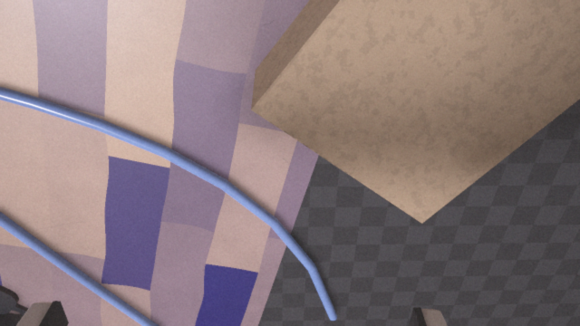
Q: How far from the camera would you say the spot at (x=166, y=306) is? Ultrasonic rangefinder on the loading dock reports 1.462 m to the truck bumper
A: 0.282 m
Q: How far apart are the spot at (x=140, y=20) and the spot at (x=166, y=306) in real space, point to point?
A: 0.19 m
